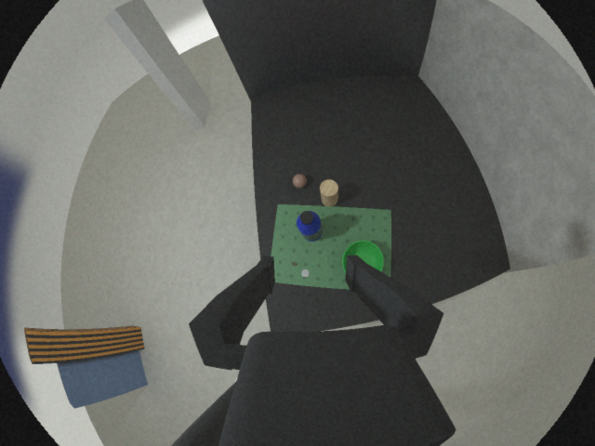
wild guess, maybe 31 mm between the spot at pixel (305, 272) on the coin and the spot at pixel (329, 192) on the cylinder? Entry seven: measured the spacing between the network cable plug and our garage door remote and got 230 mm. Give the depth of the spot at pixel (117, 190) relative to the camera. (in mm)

about 1755 mm

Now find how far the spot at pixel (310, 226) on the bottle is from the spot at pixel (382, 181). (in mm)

about 301 mm

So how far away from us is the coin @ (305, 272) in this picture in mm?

about 552 mm

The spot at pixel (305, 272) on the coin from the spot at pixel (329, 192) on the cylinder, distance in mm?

about 228 mm

